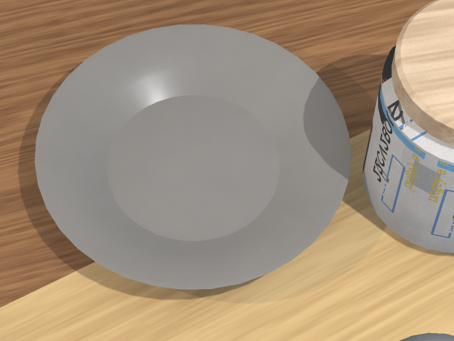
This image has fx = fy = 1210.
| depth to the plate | 58 centimetres |
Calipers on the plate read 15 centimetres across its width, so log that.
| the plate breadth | 15 centimetres |
